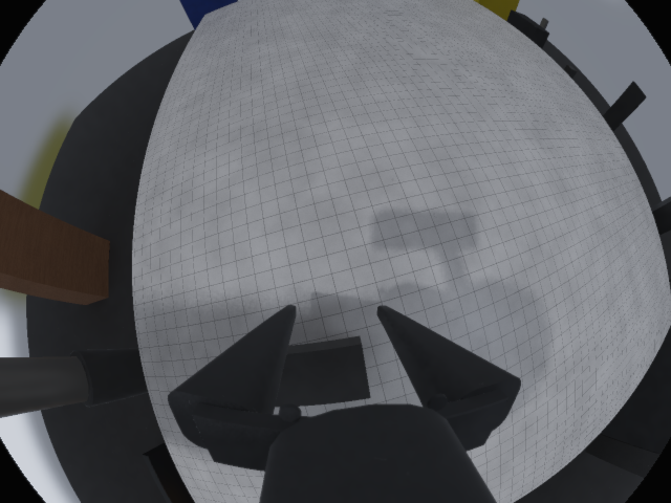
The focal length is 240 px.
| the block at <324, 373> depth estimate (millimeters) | 133 |
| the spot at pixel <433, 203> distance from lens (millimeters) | 209 |
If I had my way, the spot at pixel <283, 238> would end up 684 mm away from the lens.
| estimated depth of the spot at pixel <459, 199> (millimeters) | 208 |
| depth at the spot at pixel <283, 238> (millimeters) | 212 |
